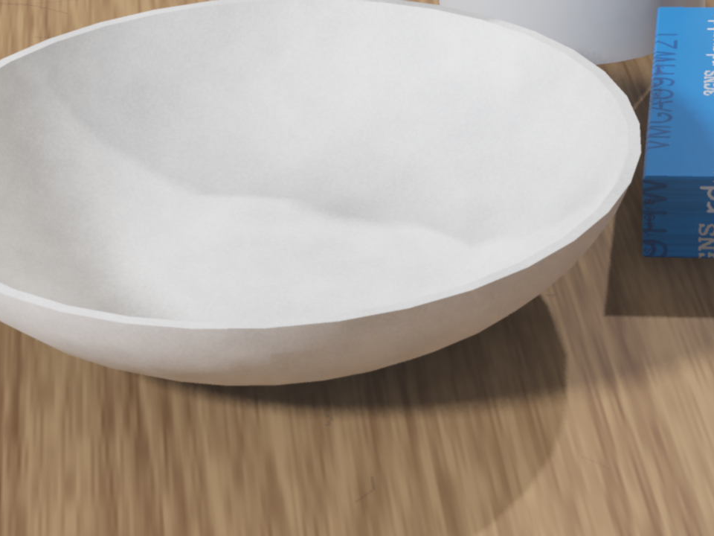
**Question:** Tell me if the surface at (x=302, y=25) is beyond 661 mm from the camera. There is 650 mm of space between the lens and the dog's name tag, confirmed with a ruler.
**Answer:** Yes

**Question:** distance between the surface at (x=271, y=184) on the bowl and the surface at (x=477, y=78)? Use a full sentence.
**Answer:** Taking depth into account, the surface at (x=271, y=184) on the bowl and the surface at (x=477, y=78) are 62 mm apart.

